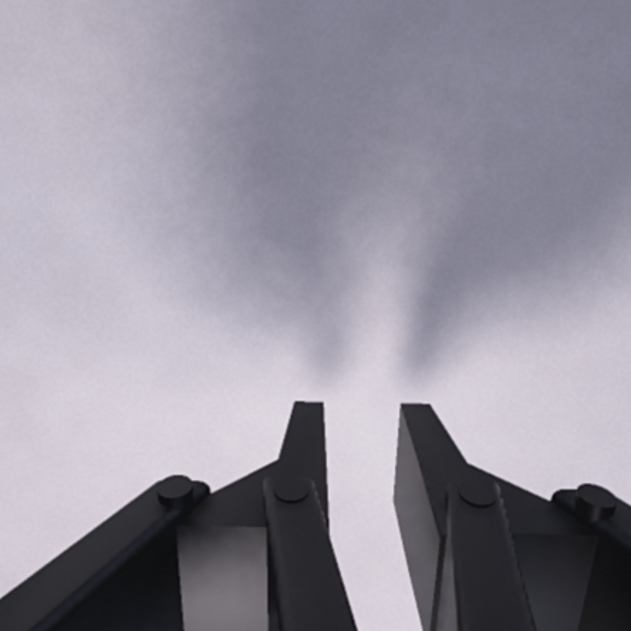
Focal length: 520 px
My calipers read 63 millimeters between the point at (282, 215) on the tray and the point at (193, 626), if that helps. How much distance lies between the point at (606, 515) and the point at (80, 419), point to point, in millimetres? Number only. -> 95
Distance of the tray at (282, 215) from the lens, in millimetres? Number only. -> 93
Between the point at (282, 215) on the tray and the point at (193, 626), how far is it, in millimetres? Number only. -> 63
